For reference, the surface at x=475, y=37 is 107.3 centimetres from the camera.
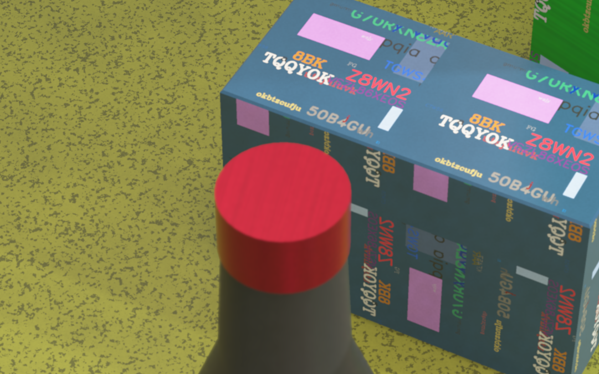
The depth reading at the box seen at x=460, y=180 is 86.2 centimetres.
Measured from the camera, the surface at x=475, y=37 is 107.3 centimetres away.
